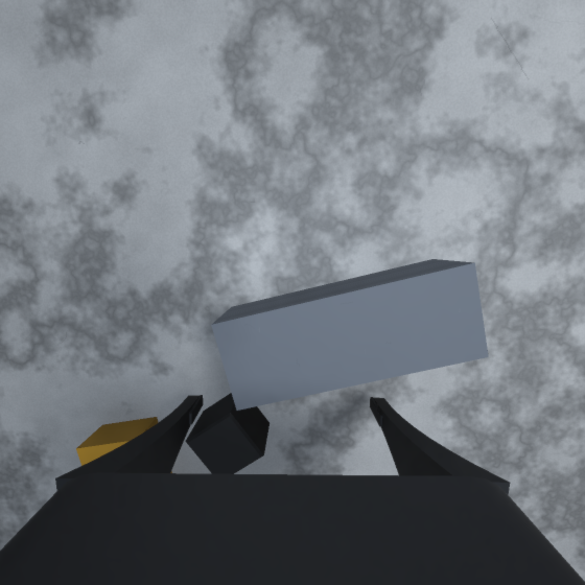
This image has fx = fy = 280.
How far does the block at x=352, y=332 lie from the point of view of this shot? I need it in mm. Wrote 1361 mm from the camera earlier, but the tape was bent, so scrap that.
approx. 104 mm

